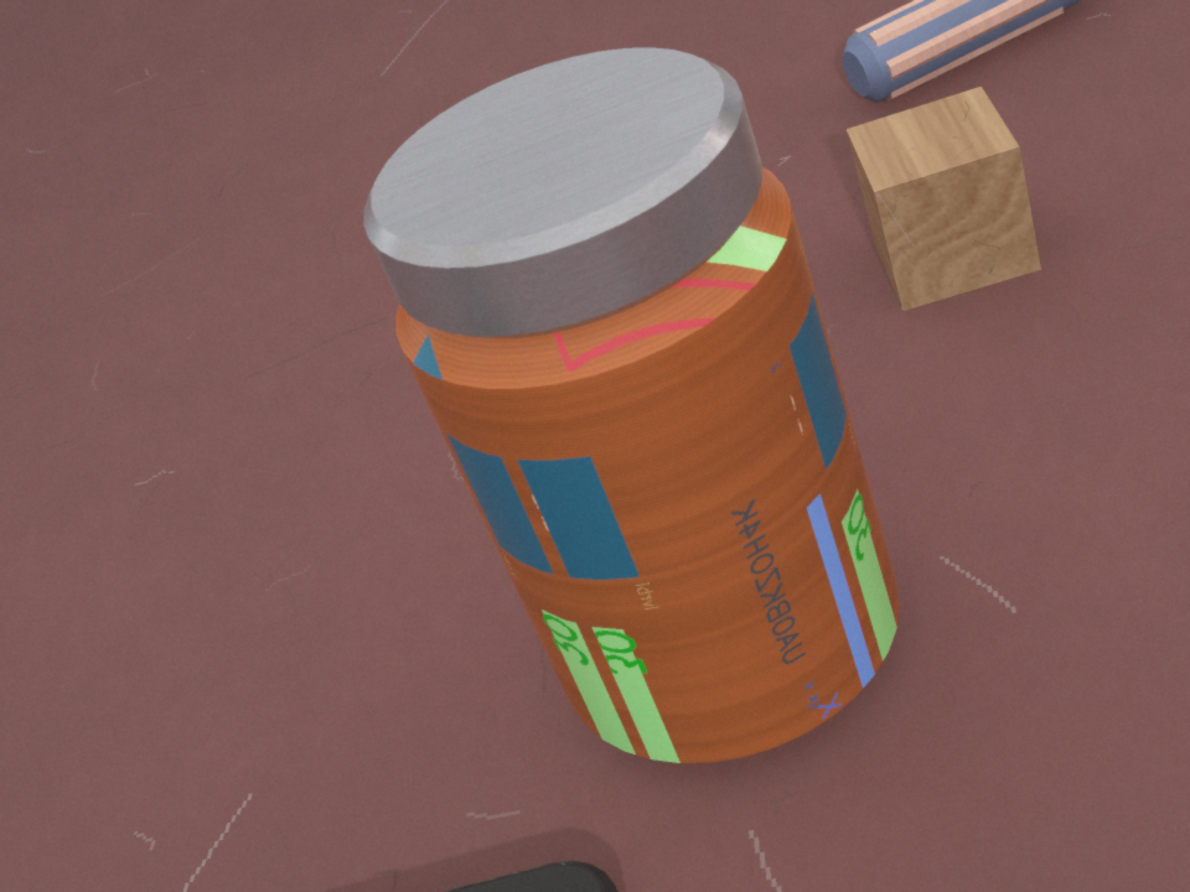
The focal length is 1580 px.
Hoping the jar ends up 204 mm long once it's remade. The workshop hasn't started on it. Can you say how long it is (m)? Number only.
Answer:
0.112
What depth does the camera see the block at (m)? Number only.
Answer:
0.326
